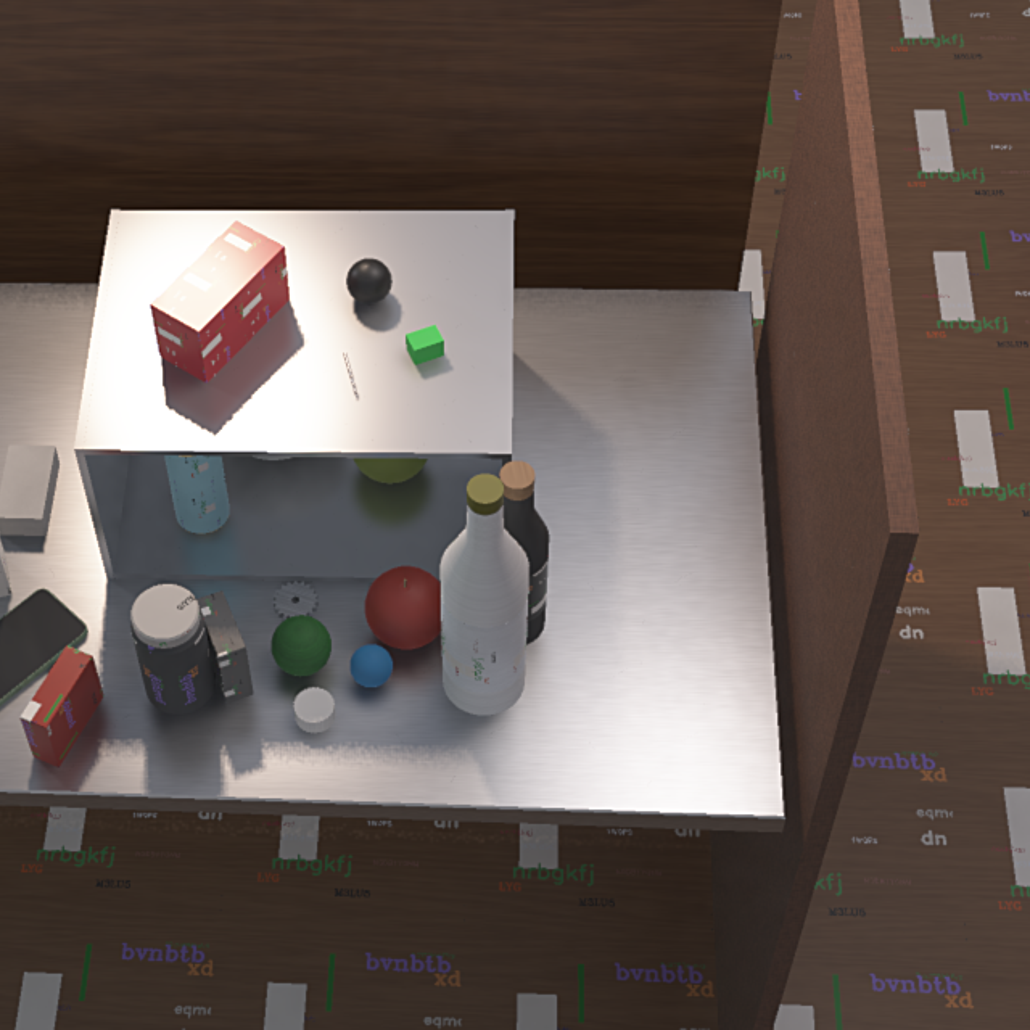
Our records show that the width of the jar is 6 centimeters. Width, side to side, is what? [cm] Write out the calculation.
Real size ≈ 6.0 cm, as given
No estimate is needed, so the answer is 6.0 cm.
